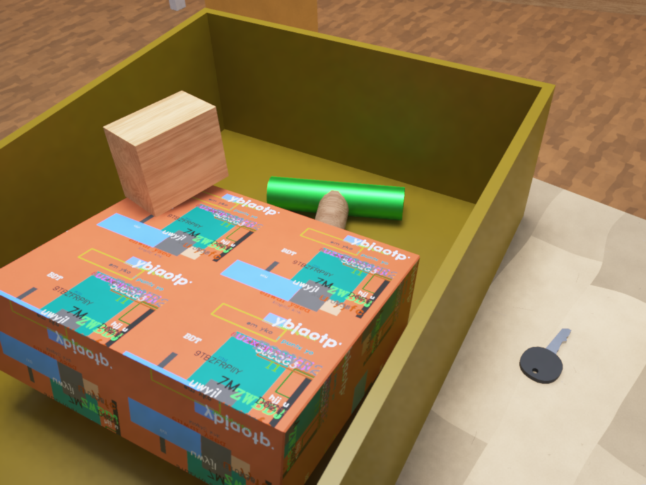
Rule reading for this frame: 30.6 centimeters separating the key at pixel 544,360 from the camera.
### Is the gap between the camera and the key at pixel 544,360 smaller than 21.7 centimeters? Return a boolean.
false

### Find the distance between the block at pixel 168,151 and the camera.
29.5 centimeters from the camera.

